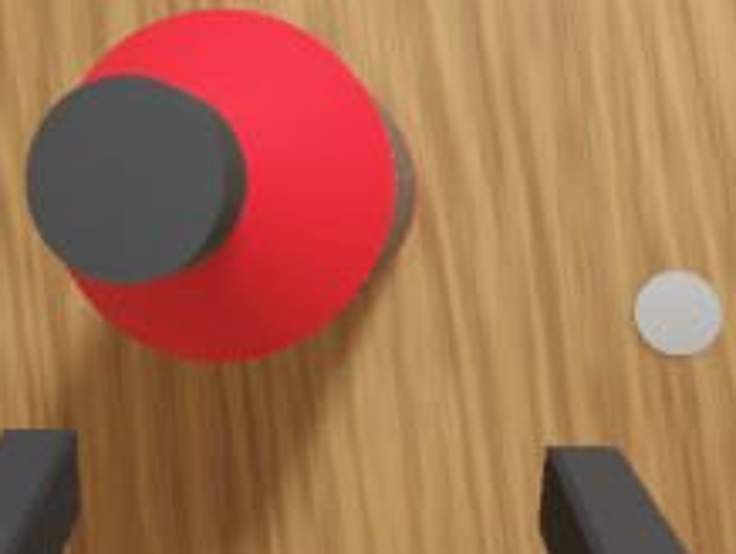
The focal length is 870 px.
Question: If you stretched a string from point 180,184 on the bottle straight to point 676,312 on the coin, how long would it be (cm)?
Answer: 18.3 cm

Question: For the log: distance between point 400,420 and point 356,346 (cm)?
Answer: 2.6 cm

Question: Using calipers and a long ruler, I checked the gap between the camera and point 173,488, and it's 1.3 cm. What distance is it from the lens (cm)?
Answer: 1.3 cm can't be right. It looks like about 28.3 cm.

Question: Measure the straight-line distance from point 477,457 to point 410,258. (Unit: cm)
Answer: 6.2 cm

